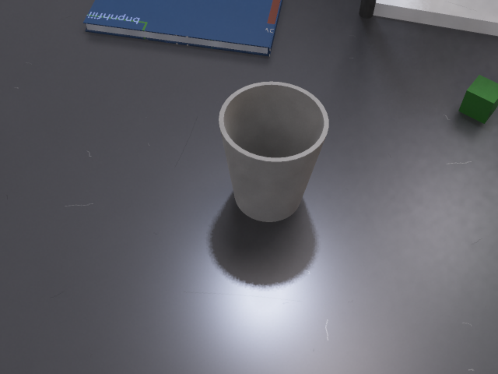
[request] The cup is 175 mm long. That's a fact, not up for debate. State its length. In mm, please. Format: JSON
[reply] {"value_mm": 175}
